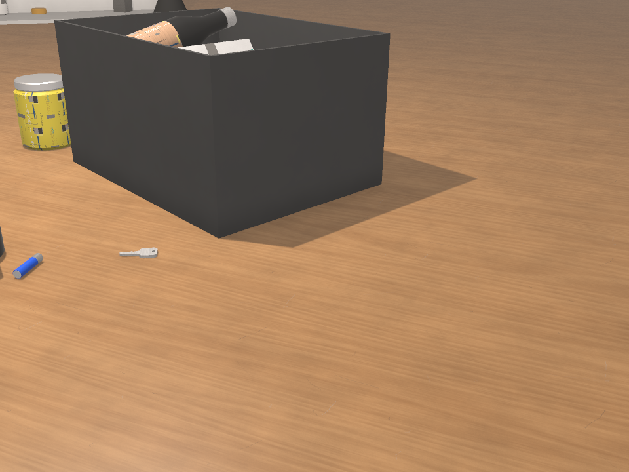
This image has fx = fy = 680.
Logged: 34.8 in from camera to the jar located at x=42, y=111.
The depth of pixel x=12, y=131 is 39 in.
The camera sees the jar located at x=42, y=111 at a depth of 34.8 in.
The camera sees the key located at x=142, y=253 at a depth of 24.5 in.
